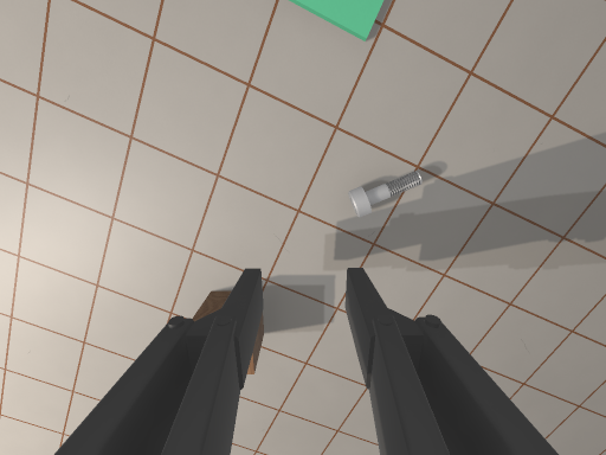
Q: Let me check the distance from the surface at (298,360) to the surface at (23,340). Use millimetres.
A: 191
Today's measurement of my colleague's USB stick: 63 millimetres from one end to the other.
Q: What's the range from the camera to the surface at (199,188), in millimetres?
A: 142
